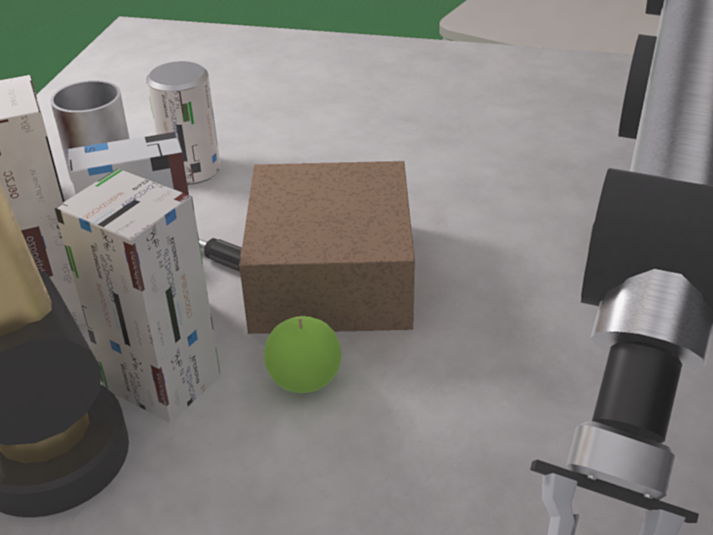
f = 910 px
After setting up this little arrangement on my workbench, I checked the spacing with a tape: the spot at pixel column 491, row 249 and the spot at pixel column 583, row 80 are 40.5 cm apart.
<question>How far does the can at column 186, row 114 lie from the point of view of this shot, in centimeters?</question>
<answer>96.3 centimetres</answer>
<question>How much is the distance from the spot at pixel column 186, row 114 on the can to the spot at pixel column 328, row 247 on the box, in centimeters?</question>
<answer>27.4 centimetres</answer>
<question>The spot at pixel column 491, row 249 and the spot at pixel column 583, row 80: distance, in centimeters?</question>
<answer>40.5 centimetres</answer>
